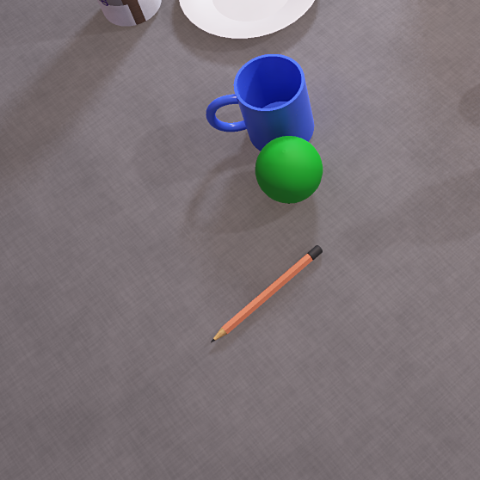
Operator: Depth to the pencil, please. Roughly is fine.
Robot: 85 cm
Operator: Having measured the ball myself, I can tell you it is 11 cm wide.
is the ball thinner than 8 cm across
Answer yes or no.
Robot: no
